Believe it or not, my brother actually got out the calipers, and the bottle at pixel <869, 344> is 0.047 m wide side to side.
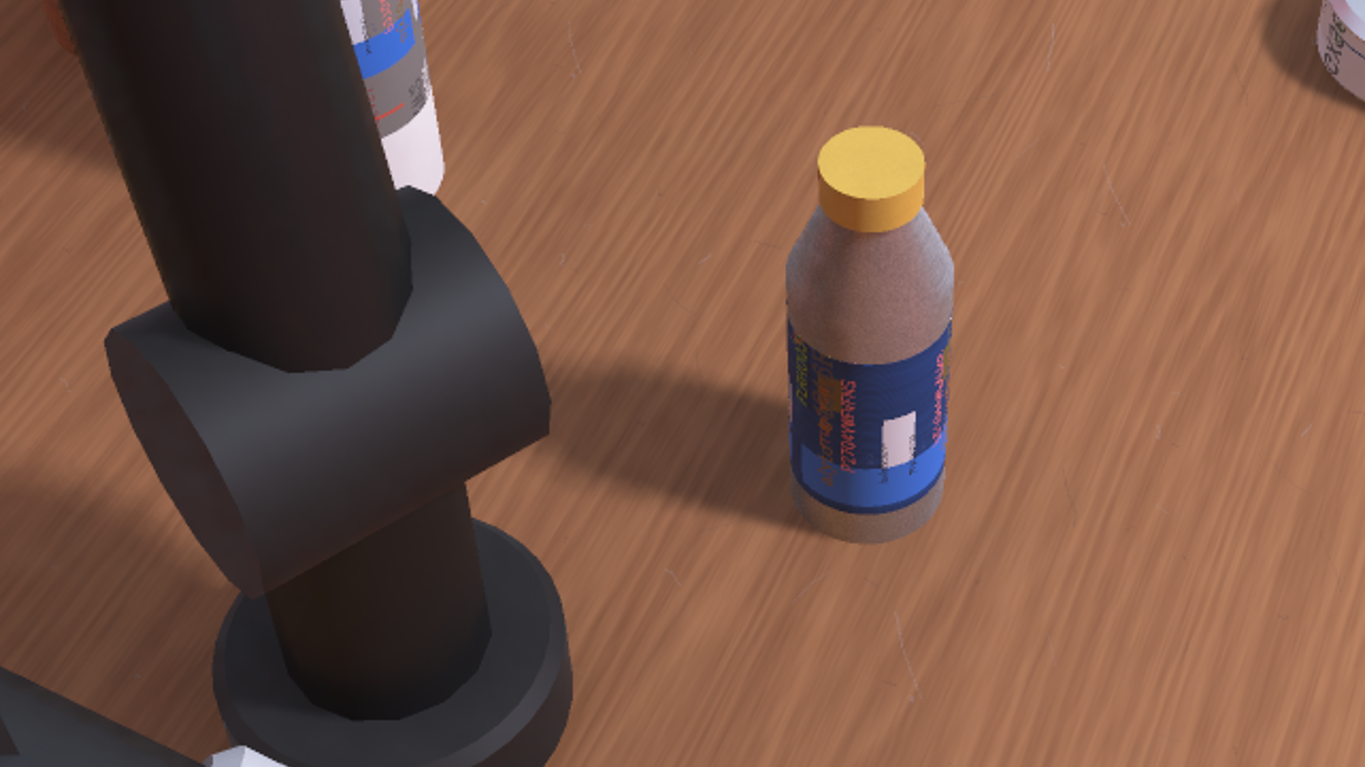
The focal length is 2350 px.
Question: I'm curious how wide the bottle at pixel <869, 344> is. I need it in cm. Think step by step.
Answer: True size = 4.7 cm (from the question)
So the width is 4.7 cm.
